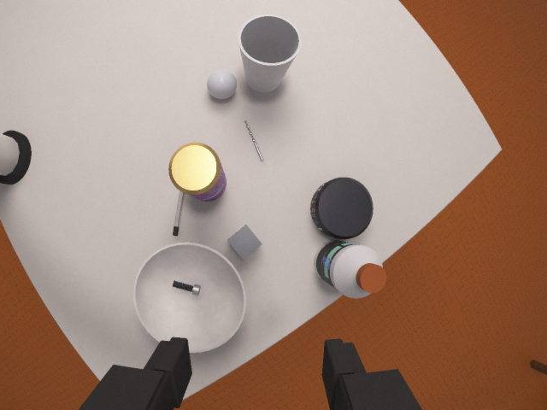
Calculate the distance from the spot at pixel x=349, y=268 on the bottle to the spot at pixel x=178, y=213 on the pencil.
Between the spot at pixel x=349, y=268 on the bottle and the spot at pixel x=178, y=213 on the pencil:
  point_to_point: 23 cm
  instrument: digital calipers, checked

The answer is 23 cm.

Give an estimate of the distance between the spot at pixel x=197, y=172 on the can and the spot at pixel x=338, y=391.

I get 23.5 cm.

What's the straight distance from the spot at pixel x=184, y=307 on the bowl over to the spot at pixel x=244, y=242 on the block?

I get 12.9 cm.

